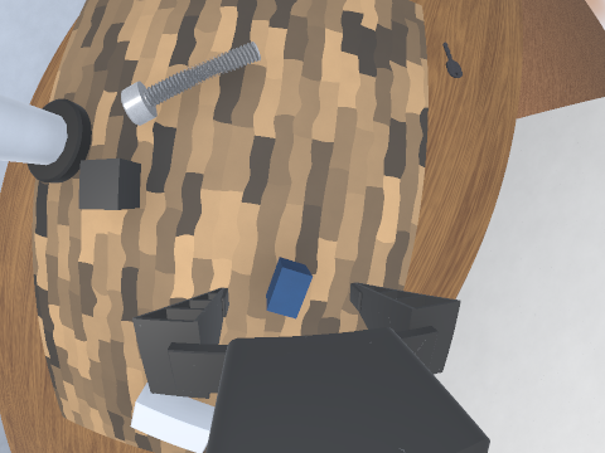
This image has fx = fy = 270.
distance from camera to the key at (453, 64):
24.9 cm
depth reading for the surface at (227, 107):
22.1 cm
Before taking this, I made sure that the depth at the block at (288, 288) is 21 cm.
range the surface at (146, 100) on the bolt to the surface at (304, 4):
19.1 cm
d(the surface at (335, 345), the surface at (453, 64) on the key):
33.5 cm
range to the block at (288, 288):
21 cm
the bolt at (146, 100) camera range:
18.7 cm
